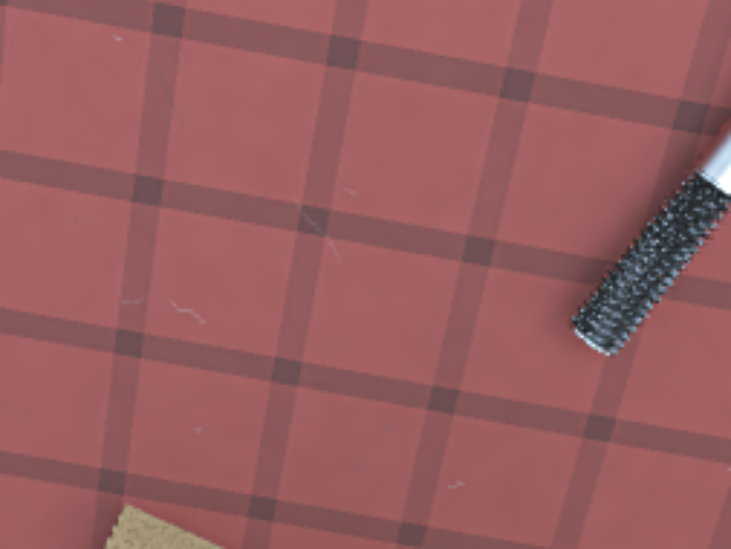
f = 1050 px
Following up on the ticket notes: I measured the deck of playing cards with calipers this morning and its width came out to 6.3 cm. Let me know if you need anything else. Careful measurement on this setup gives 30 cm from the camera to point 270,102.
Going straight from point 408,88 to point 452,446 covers 11.5 cm.
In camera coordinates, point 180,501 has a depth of 34.3 cm.
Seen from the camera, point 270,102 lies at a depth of 30 cm.
